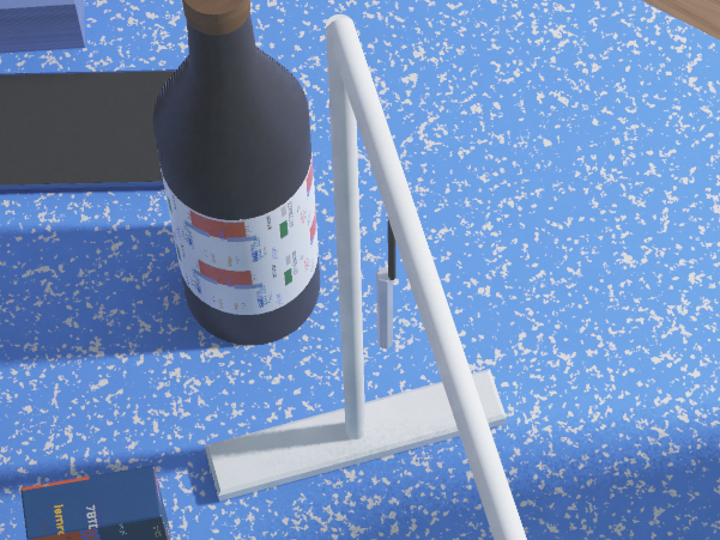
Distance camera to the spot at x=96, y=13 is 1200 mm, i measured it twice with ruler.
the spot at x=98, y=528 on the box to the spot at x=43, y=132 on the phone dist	249 mm.
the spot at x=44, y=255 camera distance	1138 mm.
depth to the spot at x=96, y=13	1200 mm.
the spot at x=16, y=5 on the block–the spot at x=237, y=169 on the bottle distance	244 mm.
